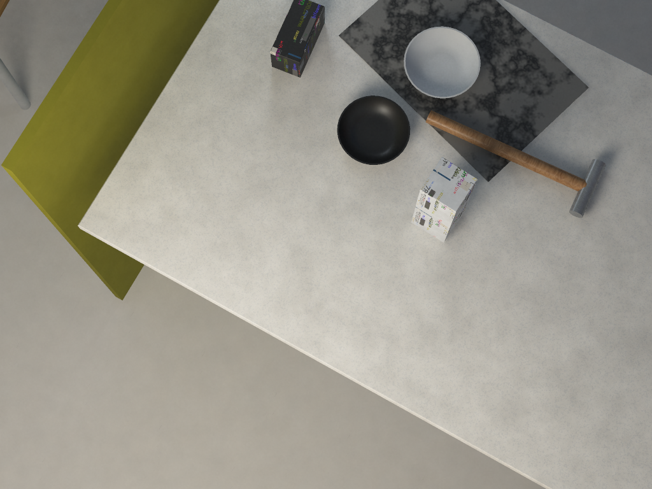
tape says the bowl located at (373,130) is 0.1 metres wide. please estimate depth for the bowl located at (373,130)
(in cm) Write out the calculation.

Actual span ≈ 10.0 cm, as given
Edge pixels: (337, 130), (409, 130)
Apparent span = 409 - 337 = 72 px
Focal length ≈ 1220 px
Depth = focal length · actual span / apparent span = 1220 · 10.0 / 72 = 169.4 cm
